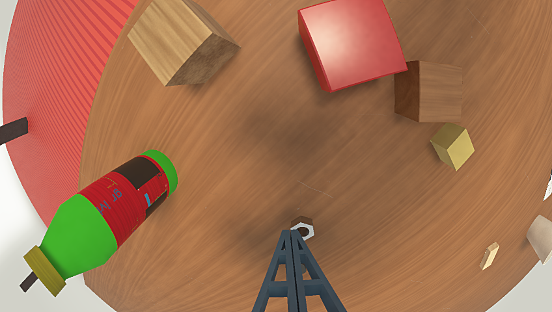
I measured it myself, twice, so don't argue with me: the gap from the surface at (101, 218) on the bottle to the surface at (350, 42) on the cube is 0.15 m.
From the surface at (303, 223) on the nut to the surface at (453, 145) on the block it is 0.121 m.
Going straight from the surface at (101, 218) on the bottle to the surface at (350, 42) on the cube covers 0.15 m.
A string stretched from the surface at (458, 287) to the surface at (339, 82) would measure 0.373 m.
